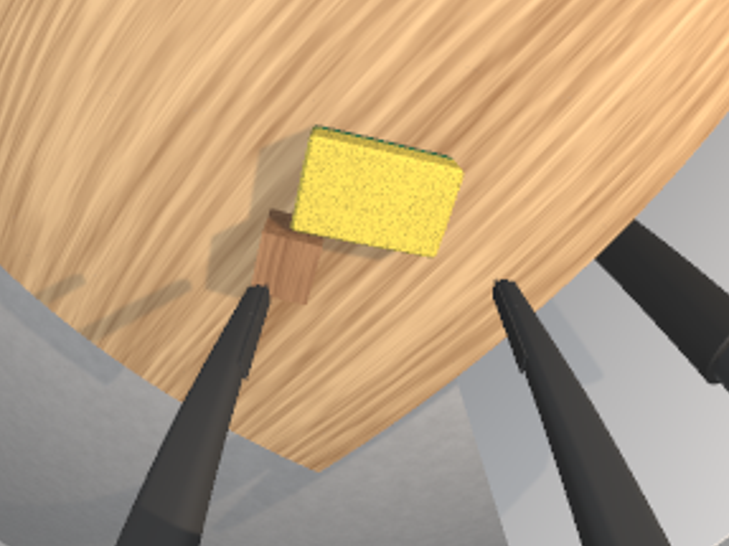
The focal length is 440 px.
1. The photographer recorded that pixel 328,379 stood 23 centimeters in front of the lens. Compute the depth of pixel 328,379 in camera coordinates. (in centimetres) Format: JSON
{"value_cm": 23}
